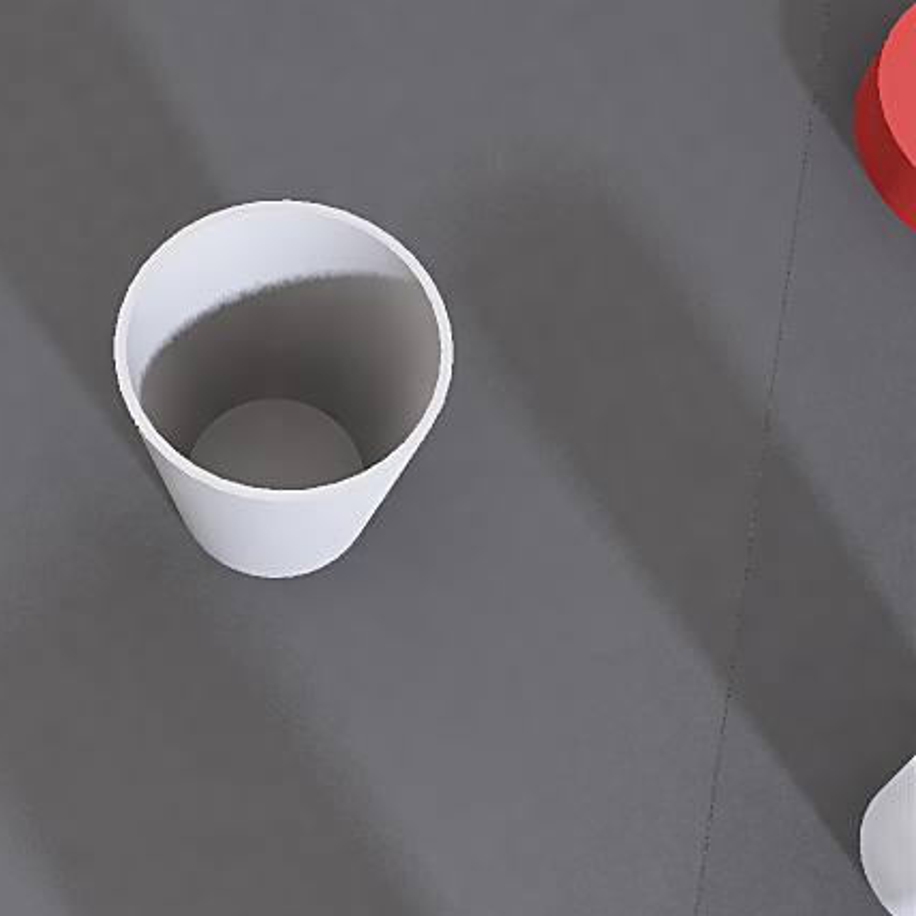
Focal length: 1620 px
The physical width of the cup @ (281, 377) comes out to 87 millimeters.
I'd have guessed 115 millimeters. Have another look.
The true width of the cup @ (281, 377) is 87 millimeters.
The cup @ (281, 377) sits 508 millimeters from the camera.
